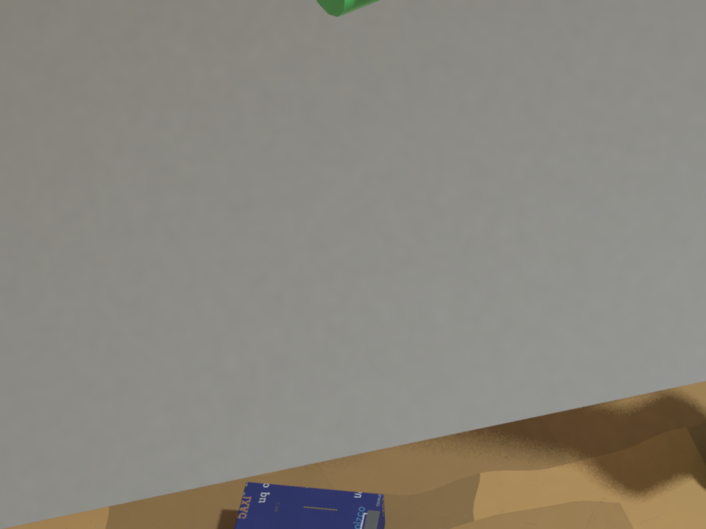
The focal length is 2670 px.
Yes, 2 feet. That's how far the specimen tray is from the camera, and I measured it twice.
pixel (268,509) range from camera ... 5.5 feet
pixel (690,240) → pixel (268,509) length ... 4.9 feet
